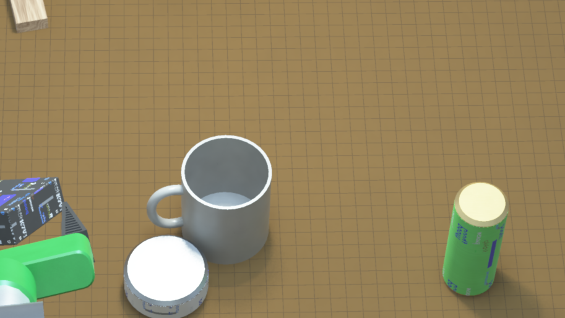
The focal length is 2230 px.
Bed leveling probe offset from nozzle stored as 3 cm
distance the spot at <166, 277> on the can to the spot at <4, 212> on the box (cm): 43
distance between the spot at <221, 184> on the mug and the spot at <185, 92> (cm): 14
